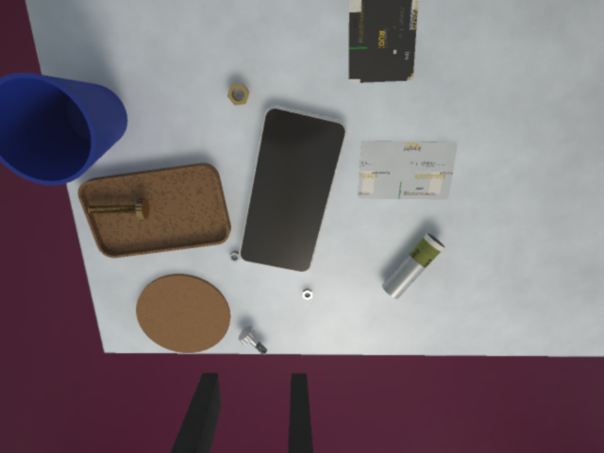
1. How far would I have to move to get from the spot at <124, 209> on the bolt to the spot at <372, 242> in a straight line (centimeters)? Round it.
Straight line: 24 centimeters.
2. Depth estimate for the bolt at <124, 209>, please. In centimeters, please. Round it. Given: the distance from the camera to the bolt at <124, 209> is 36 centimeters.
No need to estimate: it's 36 centimeters.
